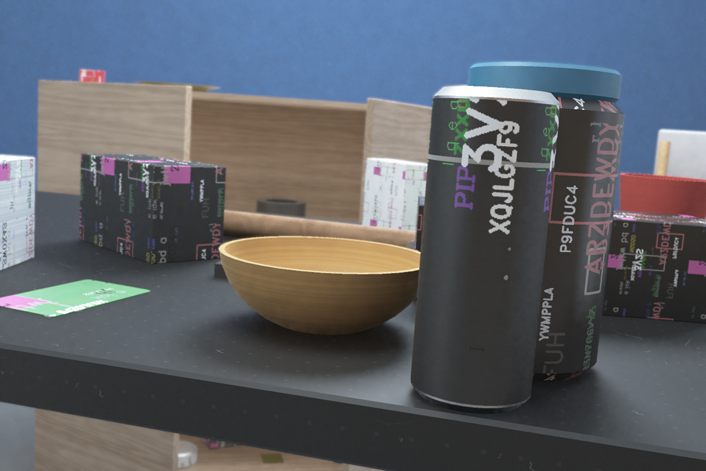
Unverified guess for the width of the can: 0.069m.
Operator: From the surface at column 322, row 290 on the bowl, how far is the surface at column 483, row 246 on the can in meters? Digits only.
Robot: 0.11
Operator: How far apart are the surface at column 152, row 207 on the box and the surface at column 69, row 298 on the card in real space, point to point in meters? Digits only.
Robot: 0.135
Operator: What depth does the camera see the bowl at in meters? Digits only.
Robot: 0.397
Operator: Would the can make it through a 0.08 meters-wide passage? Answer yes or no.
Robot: yes
